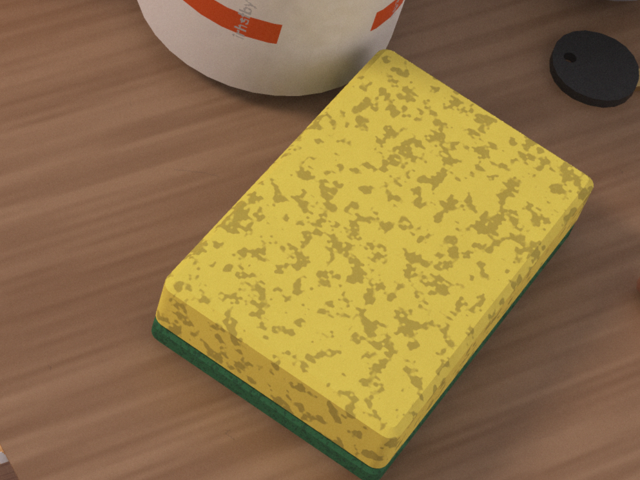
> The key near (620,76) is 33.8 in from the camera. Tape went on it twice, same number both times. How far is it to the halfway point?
16.9 in.
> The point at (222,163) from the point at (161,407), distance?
Roughly 4.1 in.
